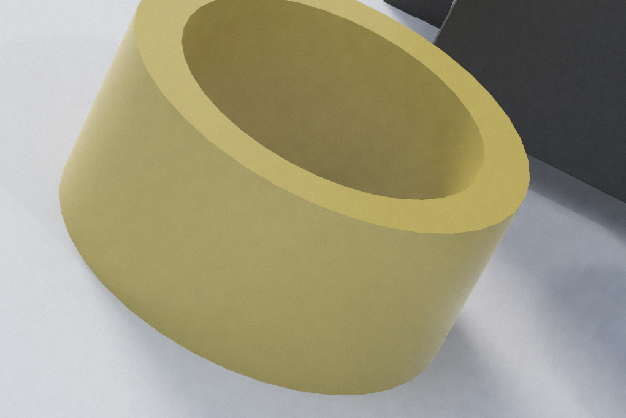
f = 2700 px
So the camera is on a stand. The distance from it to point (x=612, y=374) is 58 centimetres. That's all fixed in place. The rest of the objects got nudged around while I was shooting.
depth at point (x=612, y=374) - 58 centimetres
